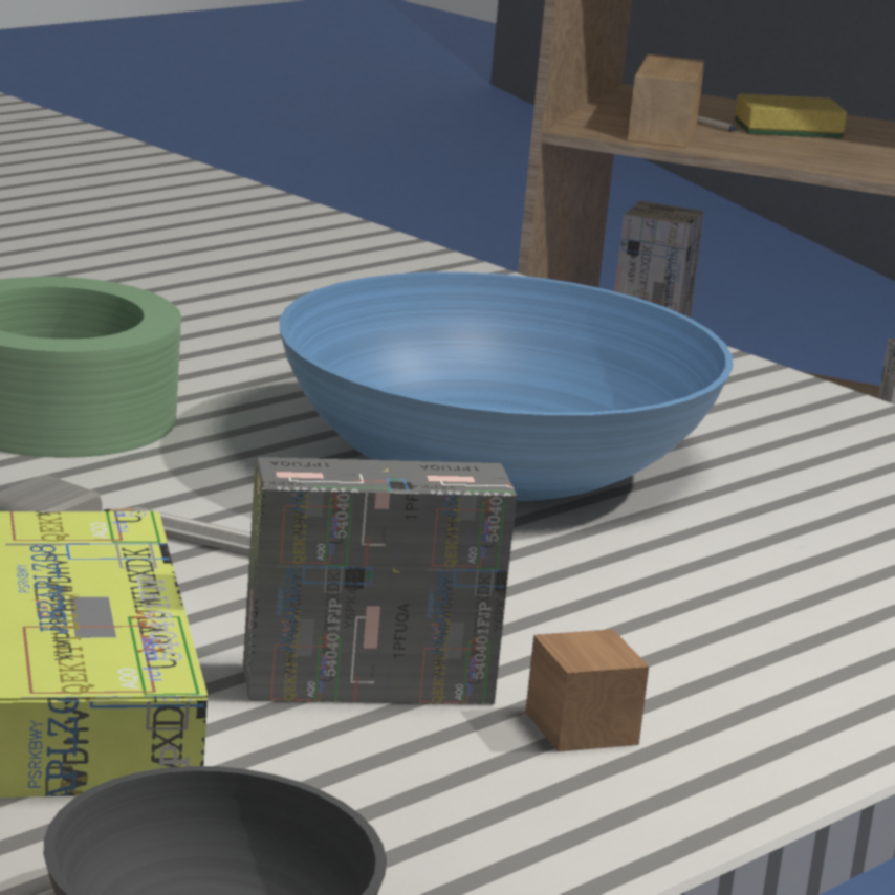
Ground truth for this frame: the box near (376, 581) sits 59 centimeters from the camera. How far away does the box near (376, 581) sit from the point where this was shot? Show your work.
Depth = 59.0 cm, as given
There's nothing to calculate: the depth is 59.0 cm.
